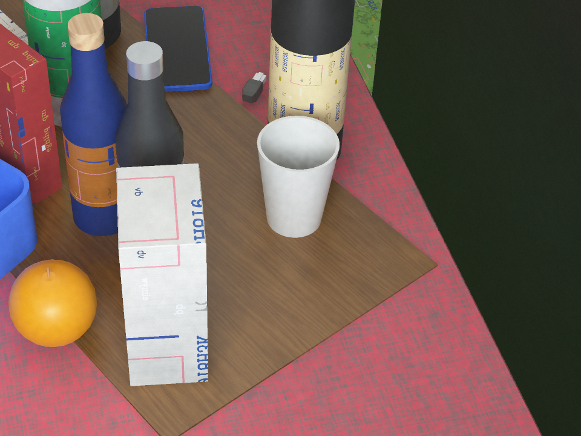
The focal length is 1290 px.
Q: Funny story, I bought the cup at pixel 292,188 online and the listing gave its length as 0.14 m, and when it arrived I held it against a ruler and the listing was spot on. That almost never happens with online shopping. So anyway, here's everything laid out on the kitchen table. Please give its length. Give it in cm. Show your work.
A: True size = 14.0 cm (given)
There's nothing to calculate: the length is 14.0 cm.
